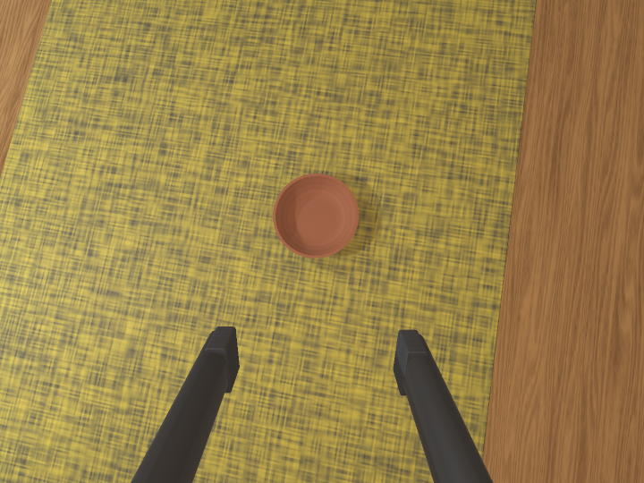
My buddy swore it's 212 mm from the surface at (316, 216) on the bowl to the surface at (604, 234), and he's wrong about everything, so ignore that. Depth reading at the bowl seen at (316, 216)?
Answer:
340 mm.
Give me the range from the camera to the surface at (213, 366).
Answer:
114 mm.
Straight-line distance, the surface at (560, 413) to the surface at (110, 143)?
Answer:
1413 mm.
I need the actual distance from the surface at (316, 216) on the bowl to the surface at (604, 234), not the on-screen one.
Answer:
1224 mm.
